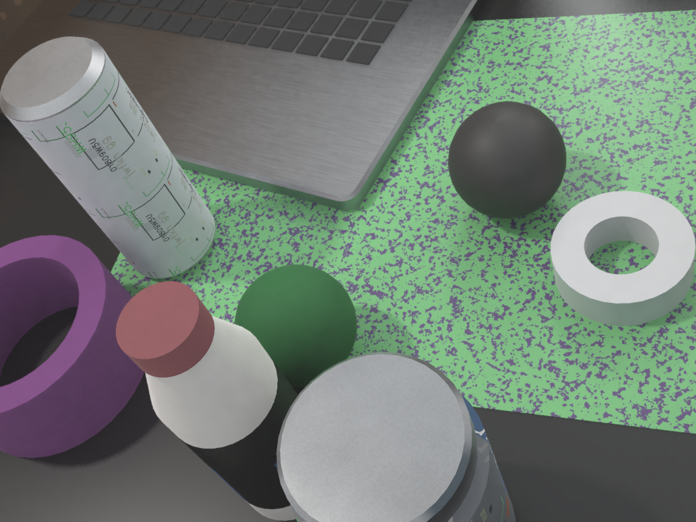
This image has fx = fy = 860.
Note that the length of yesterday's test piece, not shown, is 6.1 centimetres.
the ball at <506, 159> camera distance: 39.1 centimetres
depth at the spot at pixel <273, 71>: 53.3 centimetres
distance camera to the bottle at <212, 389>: 29.3 centimetres
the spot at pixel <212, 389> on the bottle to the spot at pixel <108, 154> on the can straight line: 15.4 centimetres
